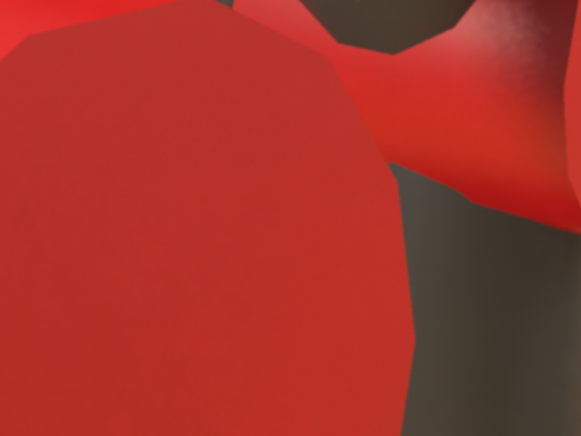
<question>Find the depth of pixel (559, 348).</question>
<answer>15.8 inches or so.</answer>
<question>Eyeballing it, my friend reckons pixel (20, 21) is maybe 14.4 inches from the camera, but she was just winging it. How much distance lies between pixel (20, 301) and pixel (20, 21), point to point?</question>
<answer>Around 0.9 inches, point to point.</answer>
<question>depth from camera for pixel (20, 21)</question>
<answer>I'd estimate 5 inches.</answer>
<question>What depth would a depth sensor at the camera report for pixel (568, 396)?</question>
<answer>I'd say 16.2 inches.</answer>
